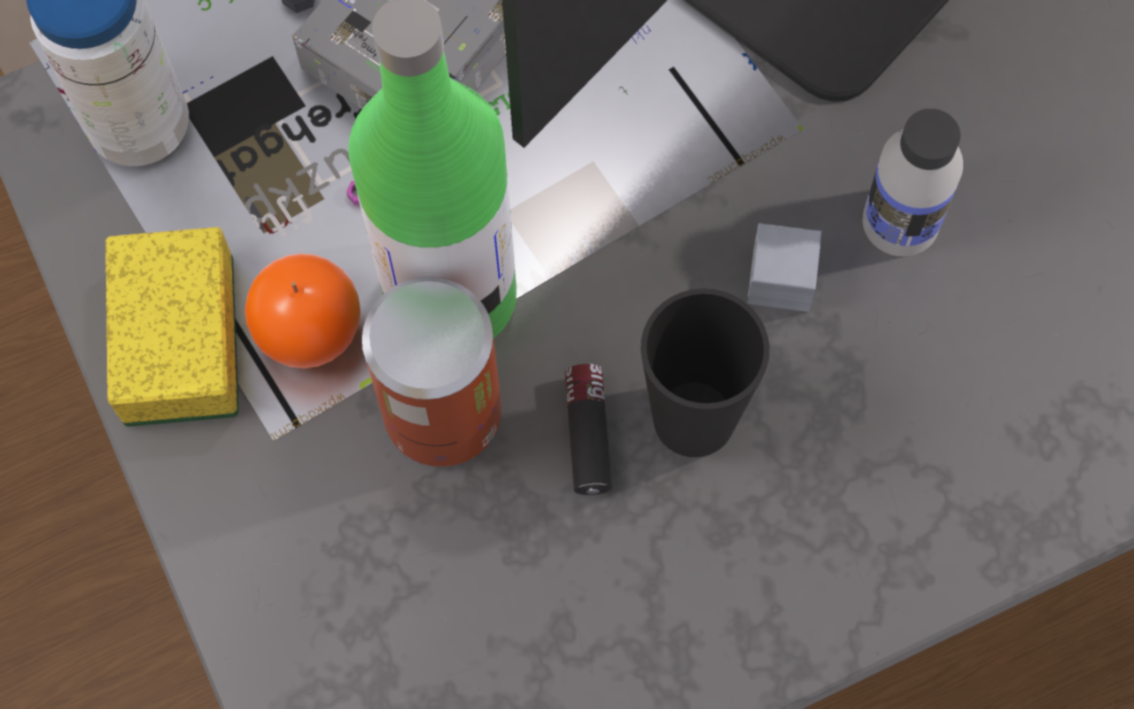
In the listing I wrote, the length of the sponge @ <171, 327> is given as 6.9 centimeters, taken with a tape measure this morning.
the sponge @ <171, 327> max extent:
6.9 centimeters.
